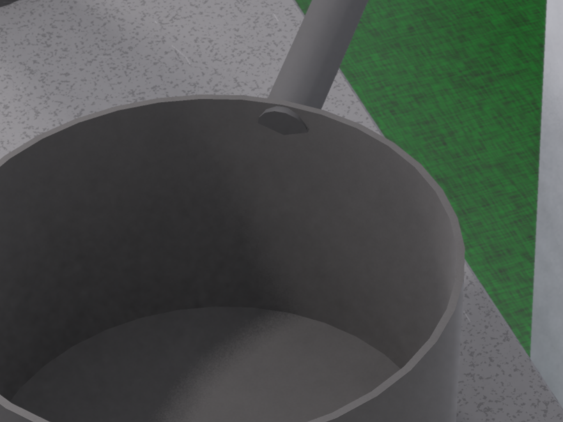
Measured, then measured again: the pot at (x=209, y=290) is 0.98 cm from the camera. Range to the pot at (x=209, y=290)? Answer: Roughly 0.984 m. The 0.98 cm figure must have the wrong number or unit.
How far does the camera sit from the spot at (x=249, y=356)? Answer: about 0.965 m
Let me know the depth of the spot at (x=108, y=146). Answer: about 0.926 m
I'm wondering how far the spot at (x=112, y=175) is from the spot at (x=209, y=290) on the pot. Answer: about 0.079 m
